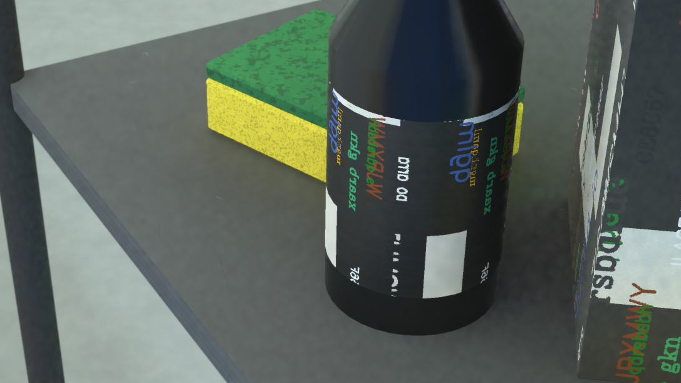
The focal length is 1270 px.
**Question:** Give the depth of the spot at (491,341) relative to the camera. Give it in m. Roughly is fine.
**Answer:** 0.4

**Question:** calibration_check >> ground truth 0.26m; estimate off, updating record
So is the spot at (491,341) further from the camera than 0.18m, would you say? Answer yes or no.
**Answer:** Yes.

